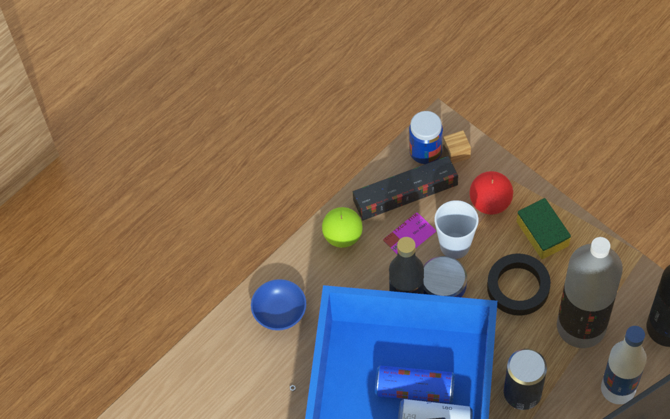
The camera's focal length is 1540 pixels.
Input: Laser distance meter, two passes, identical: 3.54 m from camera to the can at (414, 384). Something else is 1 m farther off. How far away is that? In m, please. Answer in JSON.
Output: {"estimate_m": 4.54}
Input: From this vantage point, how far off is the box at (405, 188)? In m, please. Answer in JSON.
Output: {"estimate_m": 3.81}
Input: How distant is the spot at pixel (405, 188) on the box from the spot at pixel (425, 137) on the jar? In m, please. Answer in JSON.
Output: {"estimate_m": 0.14}
